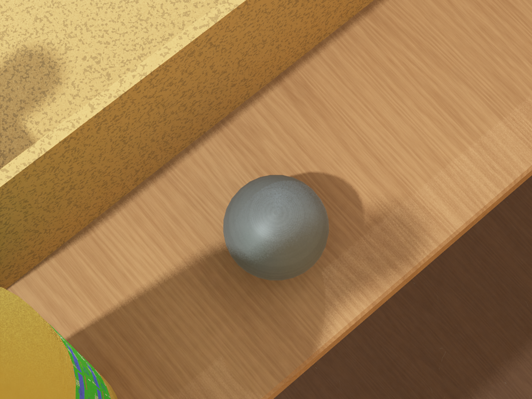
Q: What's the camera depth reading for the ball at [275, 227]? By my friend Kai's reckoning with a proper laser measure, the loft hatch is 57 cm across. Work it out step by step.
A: Actual span ≈ 5.5 cm
Endpoints: (223, 227), (328, 227)
Apparent span = 328 - 223 = 105 px
Focal length ≈ 1060 px
Distance = focal length × actual span / apparent span = 1060 × 5.5 / 105 = 55.5 cm
